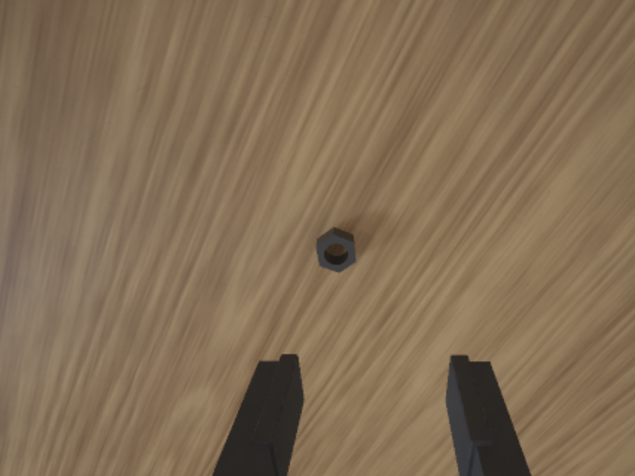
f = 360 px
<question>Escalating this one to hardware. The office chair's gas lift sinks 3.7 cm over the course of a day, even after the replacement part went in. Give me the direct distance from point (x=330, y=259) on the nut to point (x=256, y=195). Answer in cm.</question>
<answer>4.9 cm</answer>
